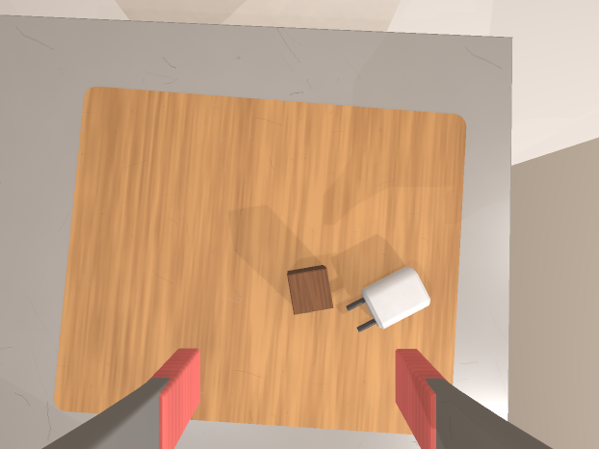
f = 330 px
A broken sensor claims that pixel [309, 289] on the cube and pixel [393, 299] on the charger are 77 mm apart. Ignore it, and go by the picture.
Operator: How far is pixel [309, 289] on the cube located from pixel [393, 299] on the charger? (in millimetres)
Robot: Around 67 mm.
